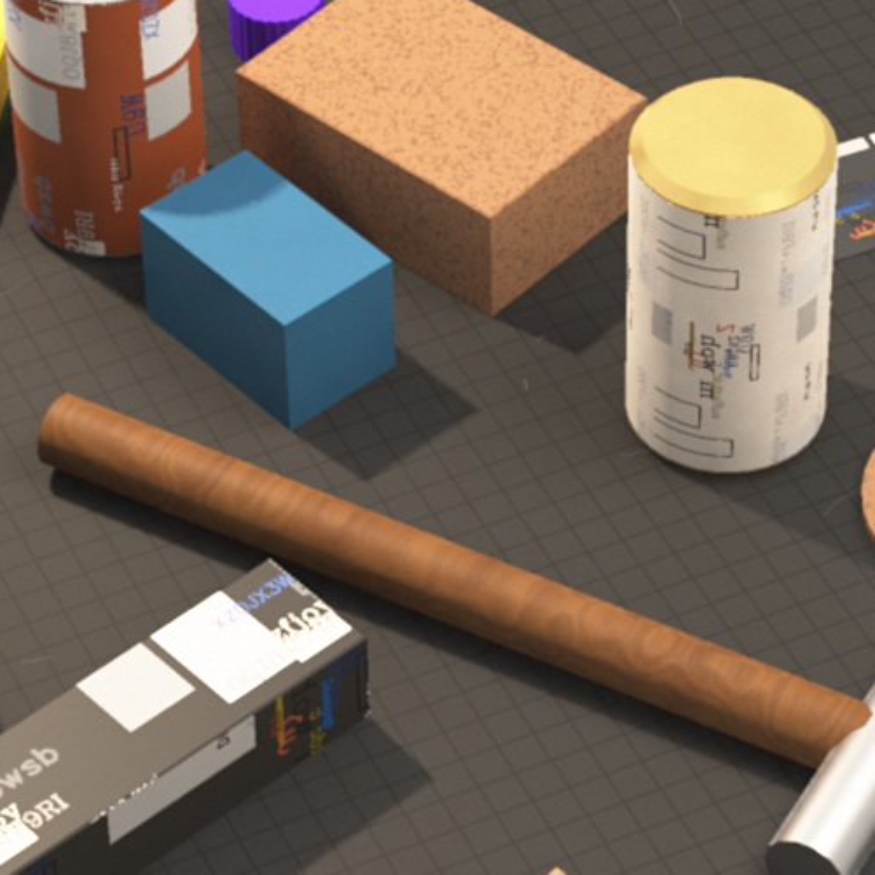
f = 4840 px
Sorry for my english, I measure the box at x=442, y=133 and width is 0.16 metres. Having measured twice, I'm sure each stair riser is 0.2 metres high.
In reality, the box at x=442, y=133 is 0.16 metres wide.
